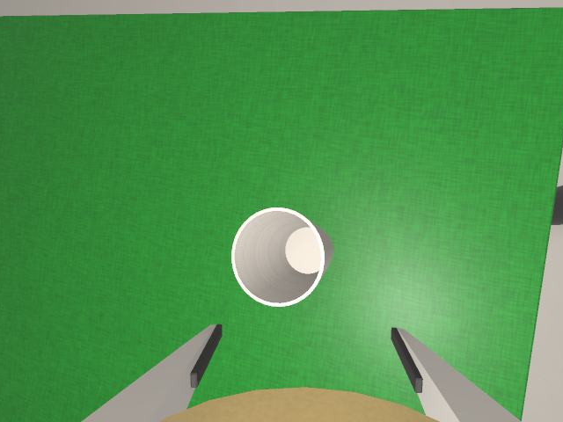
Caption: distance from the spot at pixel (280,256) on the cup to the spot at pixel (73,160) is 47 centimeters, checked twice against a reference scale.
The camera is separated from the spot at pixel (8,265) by 73 centimeters.
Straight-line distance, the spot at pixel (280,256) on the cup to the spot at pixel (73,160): 47 centimeters.
